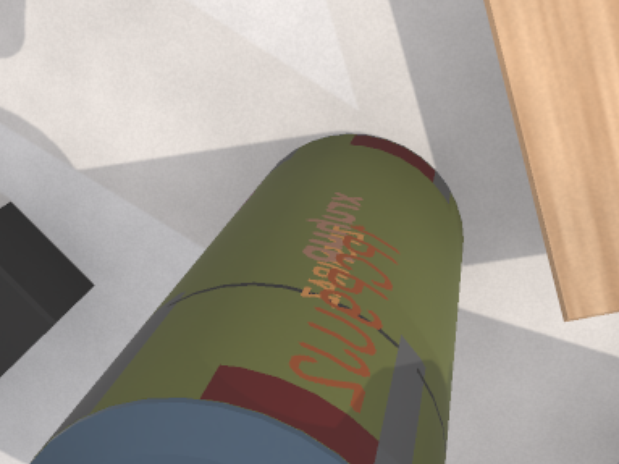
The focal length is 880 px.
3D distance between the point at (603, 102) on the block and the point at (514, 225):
0.057 m.
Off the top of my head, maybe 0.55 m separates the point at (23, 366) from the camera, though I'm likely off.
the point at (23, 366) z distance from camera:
0.259 m.
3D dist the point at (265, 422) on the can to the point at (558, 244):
0.098 m.
